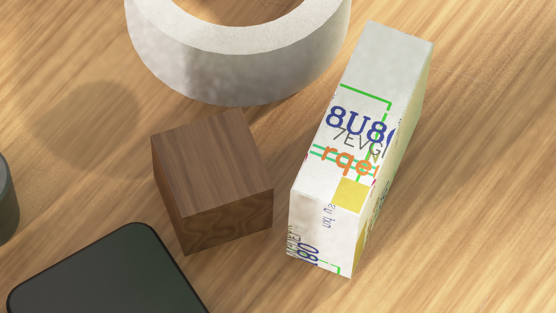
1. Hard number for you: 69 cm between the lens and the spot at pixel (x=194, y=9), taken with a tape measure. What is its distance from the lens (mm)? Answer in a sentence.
Along the camera's viewing axis, the spot at pixel (x=194, y=9) is 690mm out.
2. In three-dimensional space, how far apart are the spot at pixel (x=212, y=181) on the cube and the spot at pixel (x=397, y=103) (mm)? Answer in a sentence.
The distance from the spot at pixel (x=212, y=181) on the cube to the spot at pixel (x=397, y=103) is 68mm.
